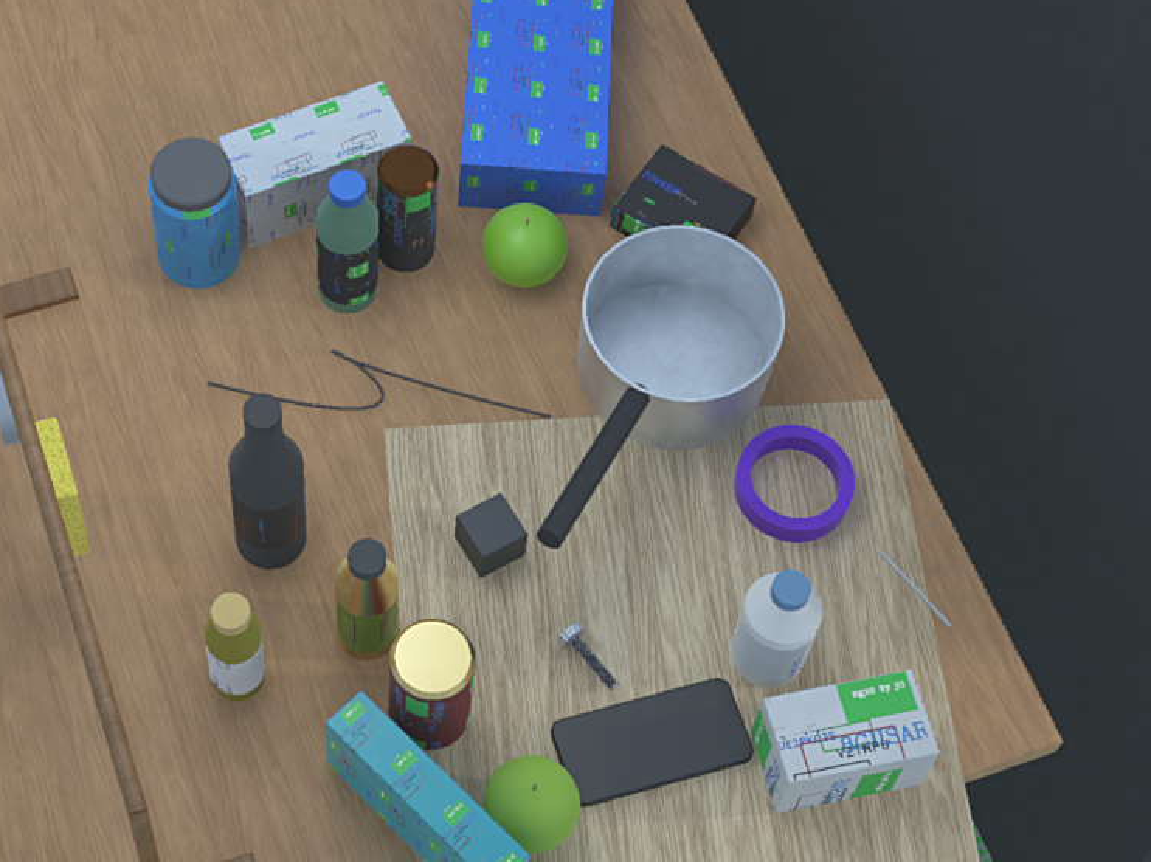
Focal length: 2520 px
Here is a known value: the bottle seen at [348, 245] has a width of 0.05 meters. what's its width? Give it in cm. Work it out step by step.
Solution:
Physical size ≈ 5.0 cm (as stated)
No estimate is needed, so the answer is 5.0 cm.
